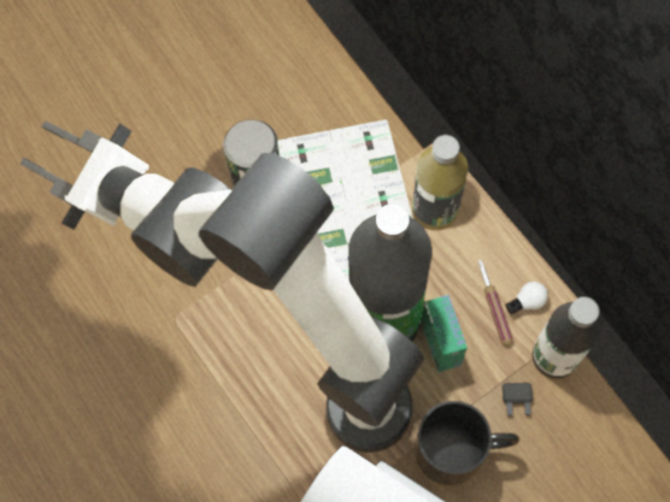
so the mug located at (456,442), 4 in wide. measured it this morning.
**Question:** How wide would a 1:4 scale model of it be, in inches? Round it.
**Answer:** 1 in

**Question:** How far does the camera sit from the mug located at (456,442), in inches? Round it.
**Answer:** Roughly 51 in

